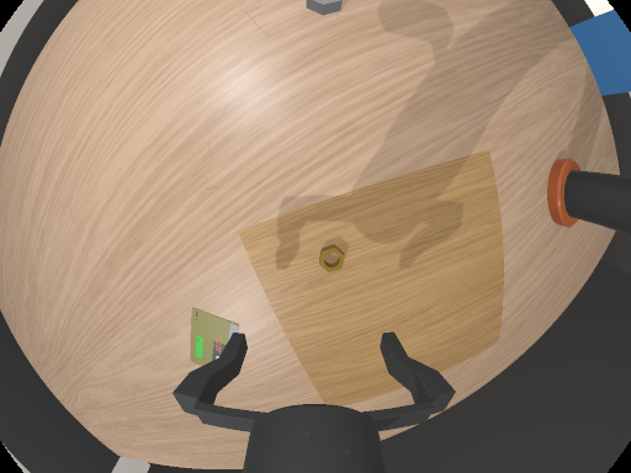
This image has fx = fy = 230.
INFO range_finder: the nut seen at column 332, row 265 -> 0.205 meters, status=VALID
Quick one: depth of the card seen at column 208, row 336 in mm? 231
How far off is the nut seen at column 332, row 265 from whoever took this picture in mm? 205
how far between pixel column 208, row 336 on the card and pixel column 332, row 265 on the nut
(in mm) 165
